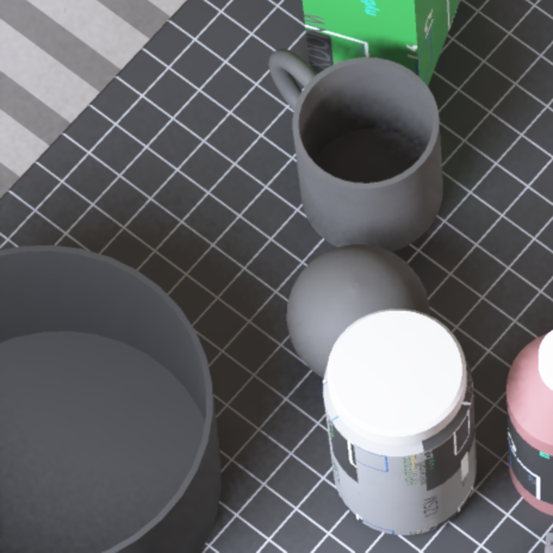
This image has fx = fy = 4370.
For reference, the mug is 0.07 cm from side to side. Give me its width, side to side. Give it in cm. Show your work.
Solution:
0.07 cm can't be right, so I'll go by the picture.
Distance ~ 215.6 cm
Edge pixels: (297, 159), (438, 125)
Apparent span = sqrt((438 - 297)**2 + (159 - 125)**2) = 145 px
Physical span = distance * apparent span / focal length = 215.6 * 145 / 4370 = 7.2 cm
